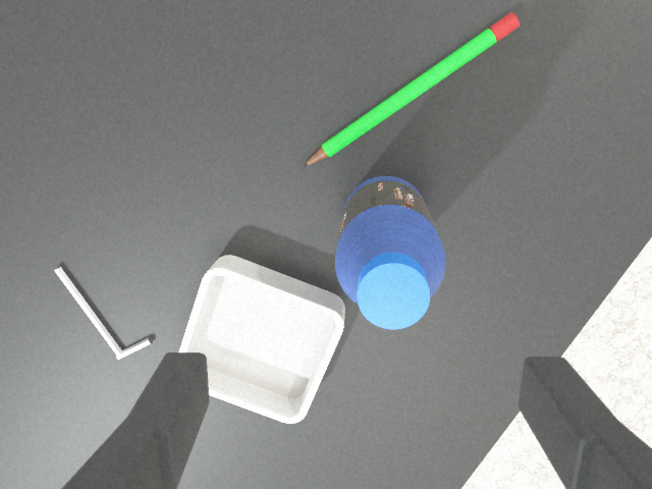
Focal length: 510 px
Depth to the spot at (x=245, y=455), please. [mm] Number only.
399
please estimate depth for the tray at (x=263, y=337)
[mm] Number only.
361
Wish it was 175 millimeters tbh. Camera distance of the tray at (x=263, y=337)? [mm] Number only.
361
